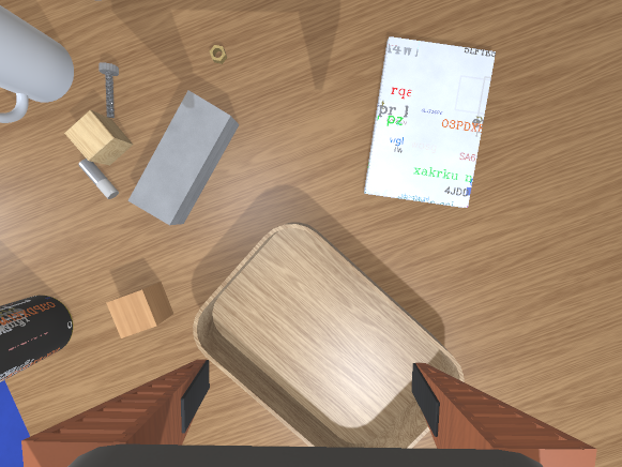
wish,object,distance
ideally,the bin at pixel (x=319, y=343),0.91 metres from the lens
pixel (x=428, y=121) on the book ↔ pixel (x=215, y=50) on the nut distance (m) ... 0.25
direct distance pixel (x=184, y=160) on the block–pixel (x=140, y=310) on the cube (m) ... 0.17
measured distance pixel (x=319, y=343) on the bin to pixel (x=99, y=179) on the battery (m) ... 0.32
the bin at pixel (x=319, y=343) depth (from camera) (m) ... 0.4
